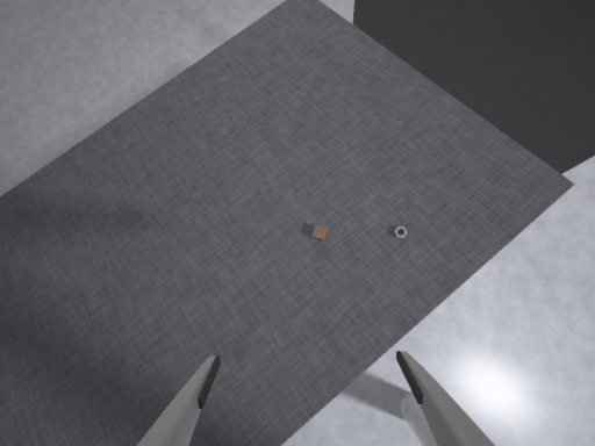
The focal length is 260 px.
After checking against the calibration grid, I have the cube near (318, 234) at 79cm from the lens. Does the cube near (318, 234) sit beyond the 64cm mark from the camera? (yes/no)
Yes.
